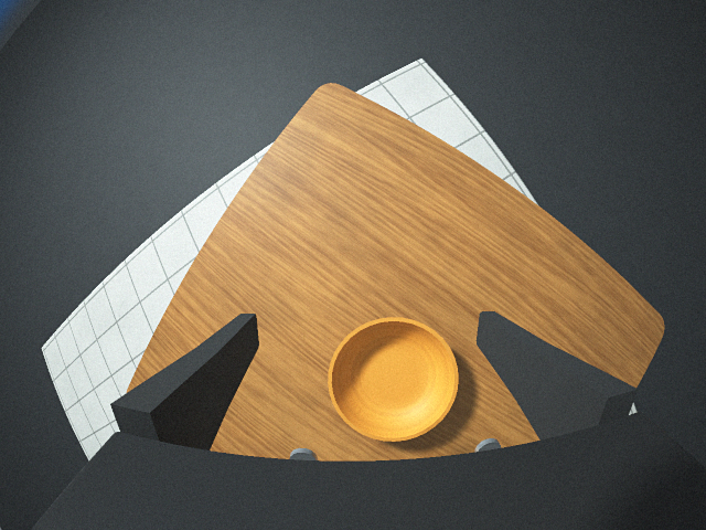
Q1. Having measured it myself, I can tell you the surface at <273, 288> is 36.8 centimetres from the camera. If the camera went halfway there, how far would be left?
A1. 18.4 centimetres

